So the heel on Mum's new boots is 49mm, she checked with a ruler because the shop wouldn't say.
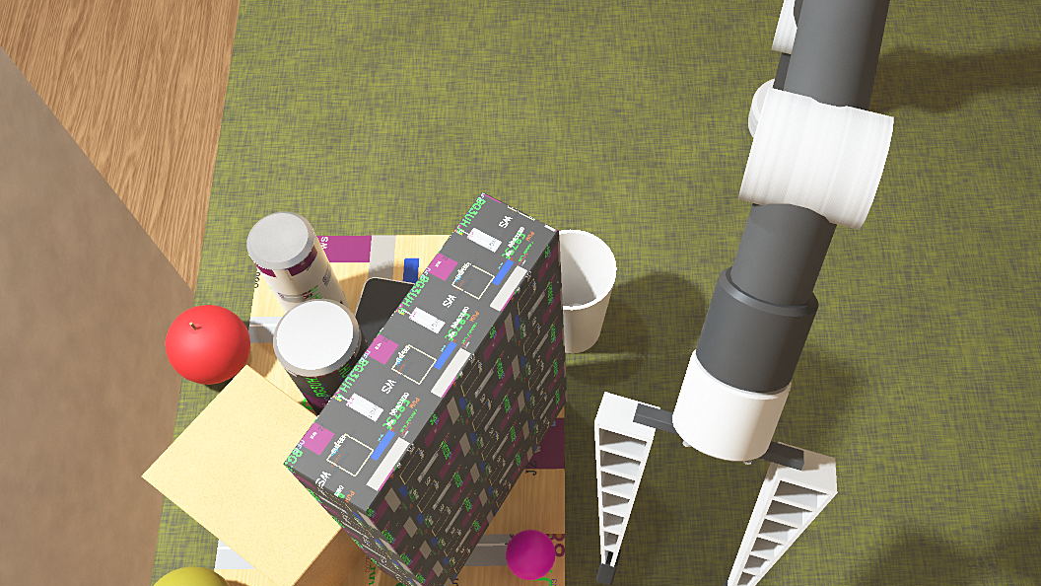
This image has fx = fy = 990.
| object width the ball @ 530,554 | 38mm |
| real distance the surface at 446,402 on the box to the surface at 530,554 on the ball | 247mm |
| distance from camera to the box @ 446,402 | 563mm |
